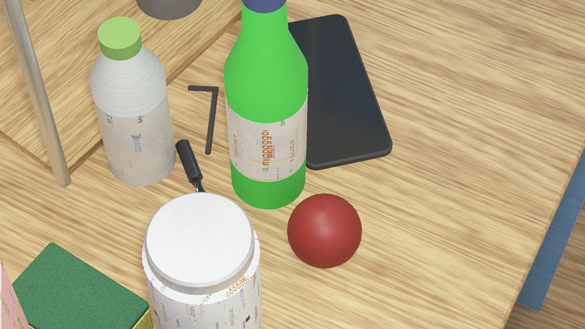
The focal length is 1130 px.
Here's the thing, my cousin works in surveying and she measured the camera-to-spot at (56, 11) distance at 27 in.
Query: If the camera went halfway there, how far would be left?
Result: 13.5 in
